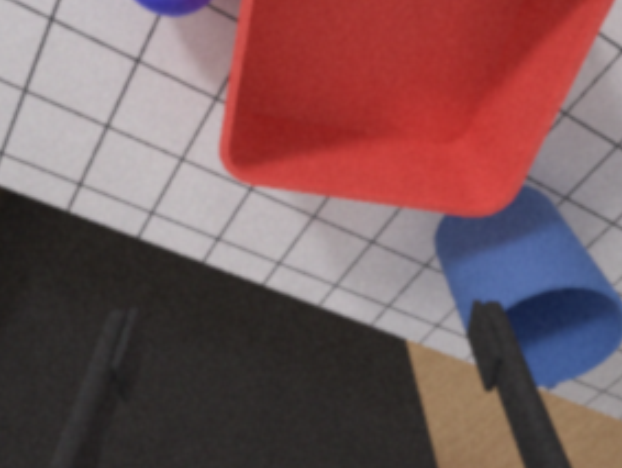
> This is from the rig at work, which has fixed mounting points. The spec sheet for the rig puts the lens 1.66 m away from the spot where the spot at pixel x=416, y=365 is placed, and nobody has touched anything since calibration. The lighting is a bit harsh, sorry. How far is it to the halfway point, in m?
0.83 m
